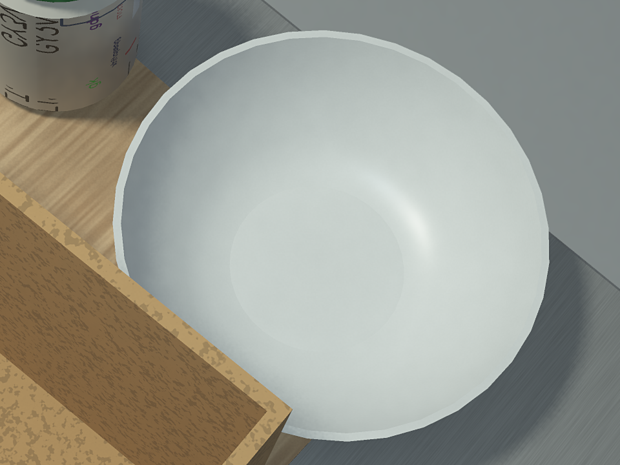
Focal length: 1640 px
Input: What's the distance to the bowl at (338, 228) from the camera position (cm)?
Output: 66.2
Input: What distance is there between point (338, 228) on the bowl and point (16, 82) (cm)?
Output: 14
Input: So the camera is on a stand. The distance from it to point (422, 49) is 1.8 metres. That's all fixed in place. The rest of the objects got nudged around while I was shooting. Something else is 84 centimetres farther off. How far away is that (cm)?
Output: 264
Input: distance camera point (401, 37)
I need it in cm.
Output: 180.2
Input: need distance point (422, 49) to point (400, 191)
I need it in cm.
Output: 113.8
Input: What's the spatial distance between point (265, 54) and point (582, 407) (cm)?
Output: 19.3
